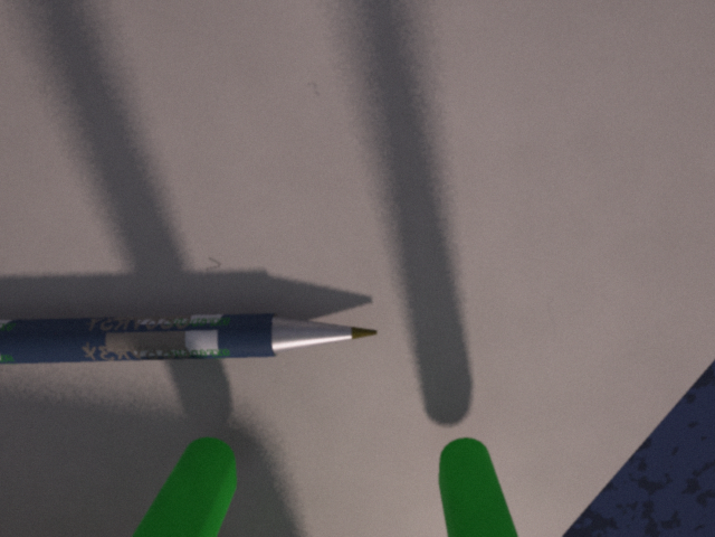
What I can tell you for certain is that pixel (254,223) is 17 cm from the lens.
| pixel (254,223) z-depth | 17 cm |
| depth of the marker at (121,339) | 16.8 cm |
